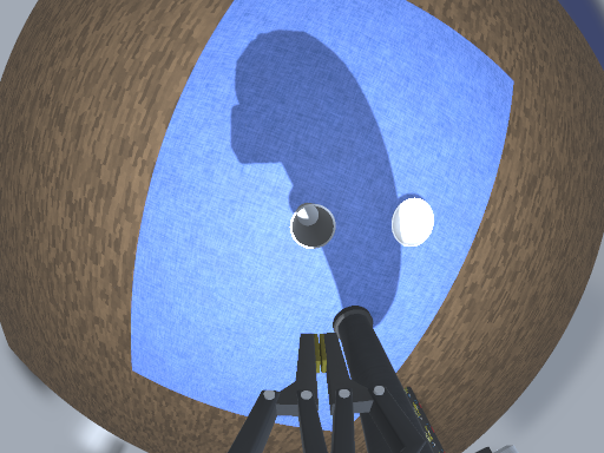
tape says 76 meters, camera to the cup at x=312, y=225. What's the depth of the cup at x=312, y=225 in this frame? 76 meters can't be right. It looks like about 0.45 meters.
